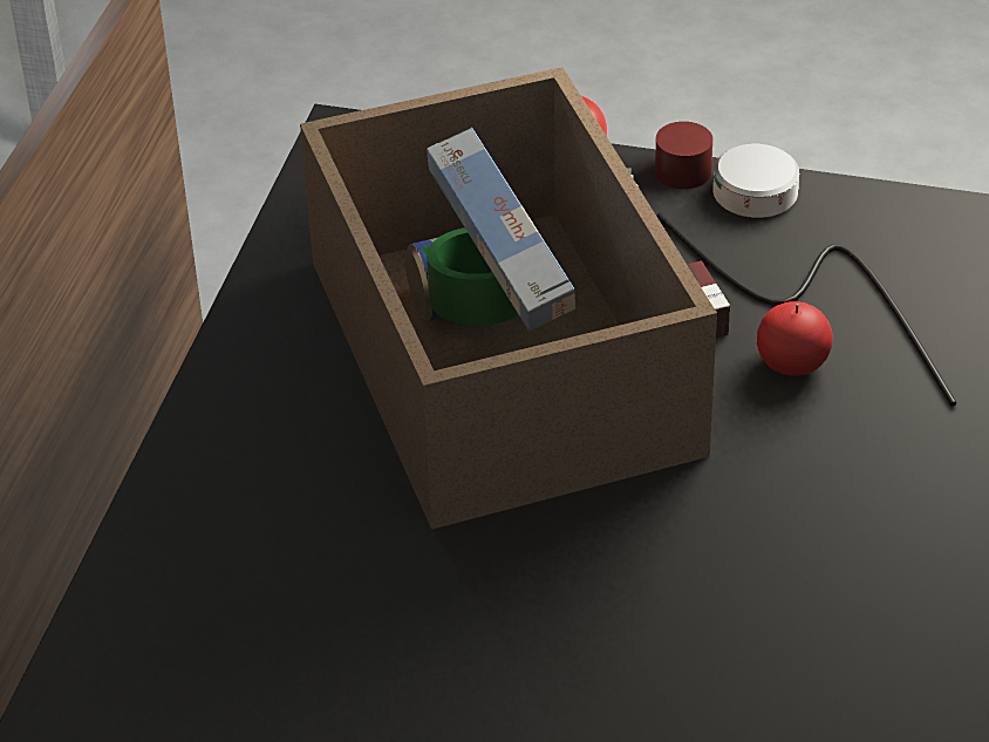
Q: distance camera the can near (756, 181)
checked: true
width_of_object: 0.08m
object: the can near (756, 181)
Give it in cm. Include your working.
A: Real span ≈ 8.0 cm (given)
Edges: (714, 181), (798, 181)
Apparent span = 798 - 714 = 84 px
Focal length ≈ 2420 px
Distance = focal length * real span / apparent span = 2420 * 8.0 / 84 = 230.5 cm
